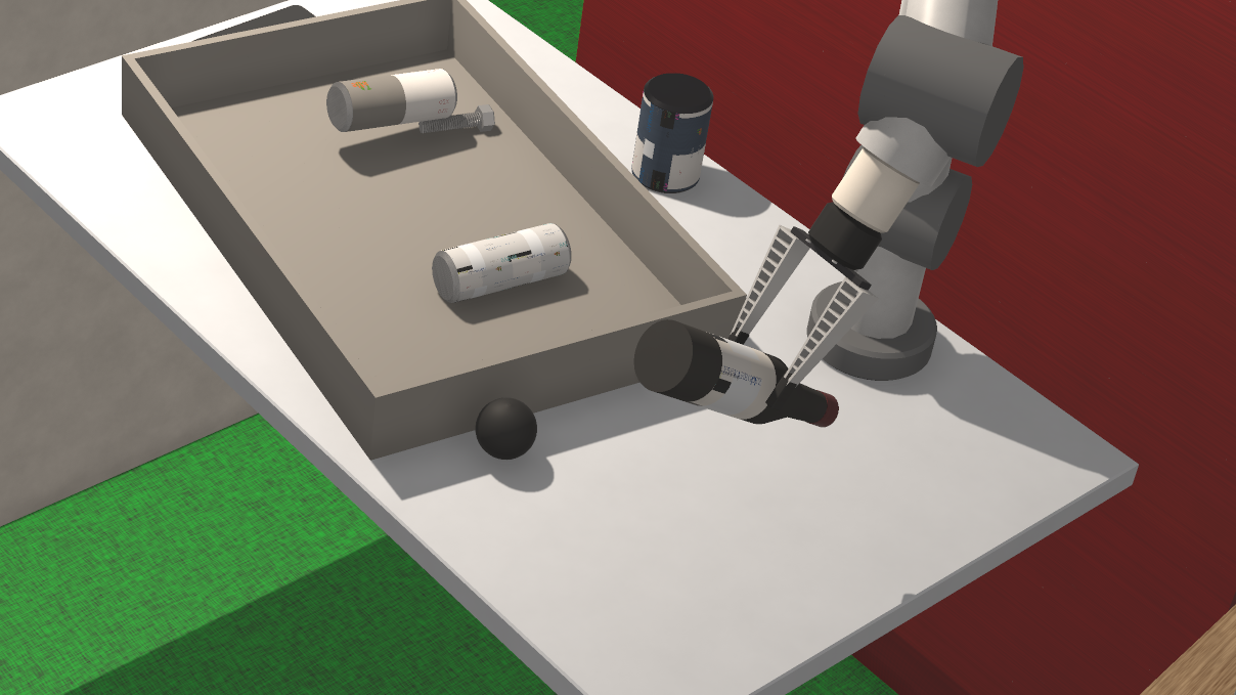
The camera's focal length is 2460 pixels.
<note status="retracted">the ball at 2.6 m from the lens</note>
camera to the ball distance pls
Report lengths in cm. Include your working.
True size ≈ 5.5 cm
Edges: (479, 442), (533, 415)
Apparent size = √((533 - 479)² + (442 - 415)²) = 60 px
Depth = focal length · true size / apparent size = 2460 · 5.5 / 60 = 225.5 cm
